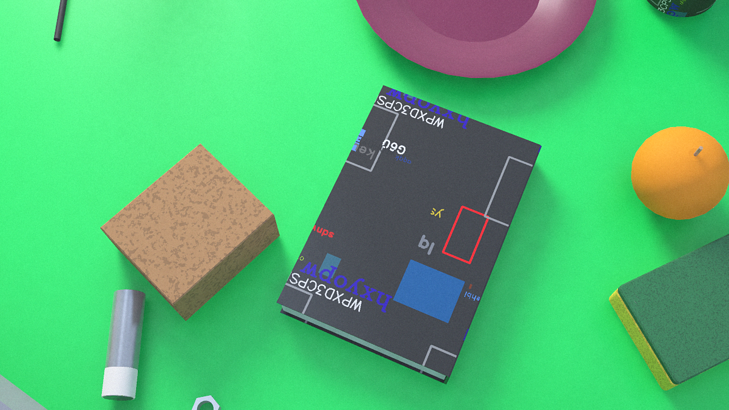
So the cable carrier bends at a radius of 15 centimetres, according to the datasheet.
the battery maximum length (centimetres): 7.1
